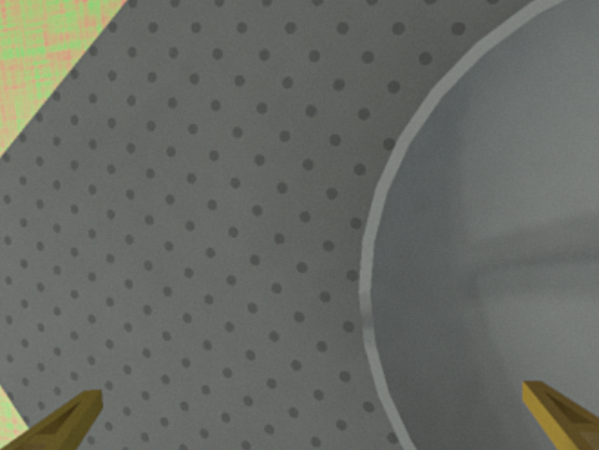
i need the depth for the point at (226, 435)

204 mm.

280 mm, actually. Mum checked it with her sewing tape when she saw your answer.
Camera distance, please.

280 mm.

